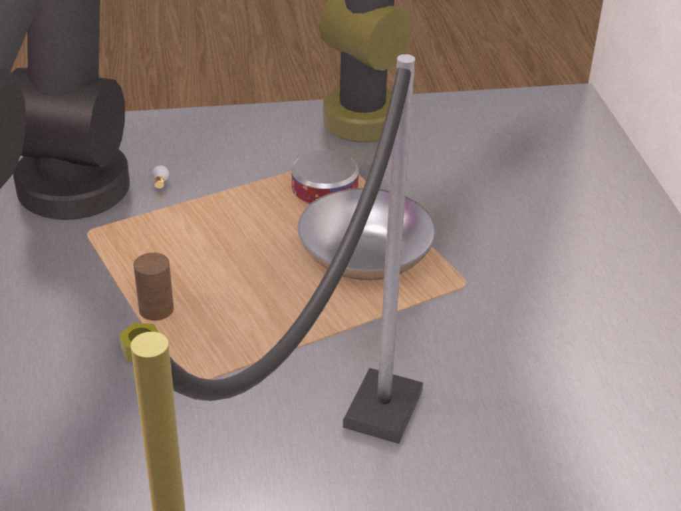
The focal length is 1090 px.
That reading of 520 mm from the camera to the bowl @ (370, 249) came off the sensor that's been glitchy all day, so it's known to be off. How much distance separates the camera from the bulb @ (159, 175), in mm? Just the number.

1391

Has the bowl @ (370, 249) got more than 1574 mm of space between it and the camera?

No.

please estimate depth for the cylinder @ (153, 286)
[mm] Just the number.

1164

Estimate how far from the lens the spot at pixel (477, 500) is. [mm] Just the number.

1012

